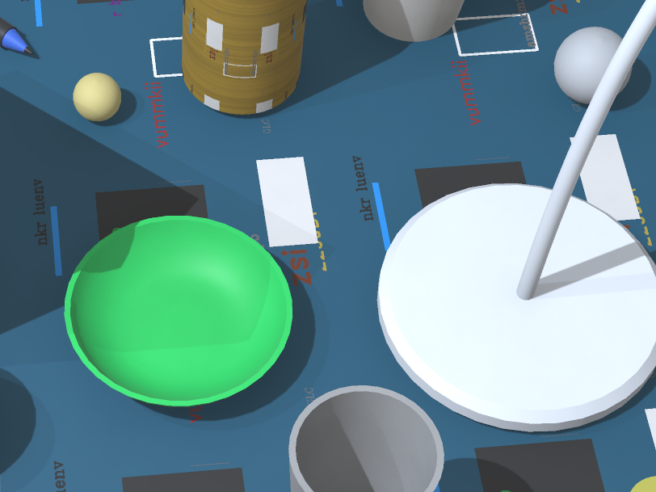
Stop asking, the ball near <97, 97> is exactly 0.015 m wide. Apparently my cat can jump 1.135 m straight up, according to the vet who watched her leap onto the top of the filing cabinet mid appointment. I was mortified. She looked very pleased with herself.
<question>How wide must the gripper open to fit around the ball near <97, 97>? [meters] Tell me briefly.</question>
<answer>0.015 m, as you mentioned.</answer>
